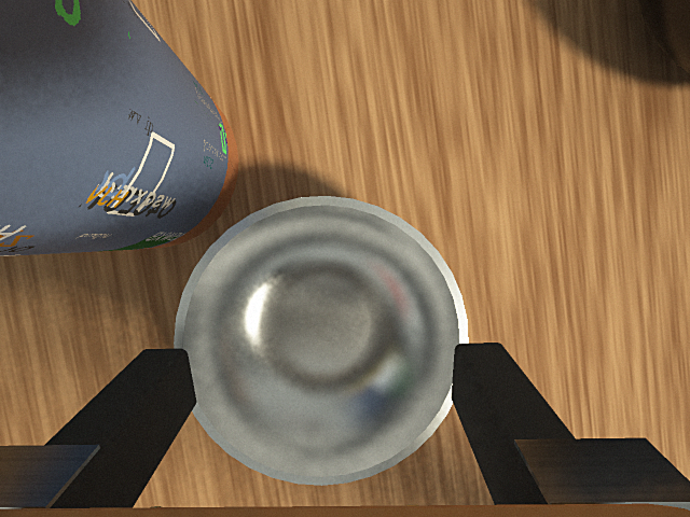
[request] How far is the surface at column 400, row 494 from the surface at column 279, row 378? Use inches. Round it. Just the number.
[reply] 3
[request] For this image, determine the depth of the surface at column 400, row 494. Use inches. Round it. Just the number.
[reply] 6
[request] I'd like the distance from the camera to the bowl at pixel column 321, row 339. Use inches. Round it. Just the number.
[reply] 6
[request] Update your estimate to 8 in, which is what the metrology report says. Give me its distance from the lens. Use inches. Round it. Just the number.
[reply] 8
